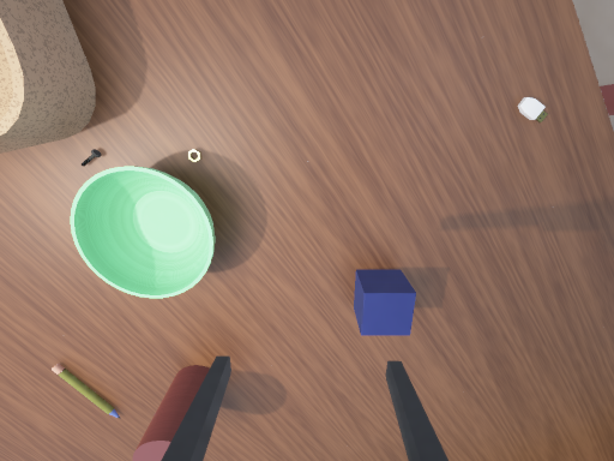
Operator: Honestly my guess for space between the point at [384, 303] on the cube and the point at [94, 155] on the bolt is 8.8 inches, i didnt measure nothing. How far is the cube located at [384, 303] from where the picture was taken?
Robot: ~9.5 inches.
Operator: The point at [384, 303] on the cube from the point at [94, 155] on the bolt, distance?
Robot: ~10.9 inches.
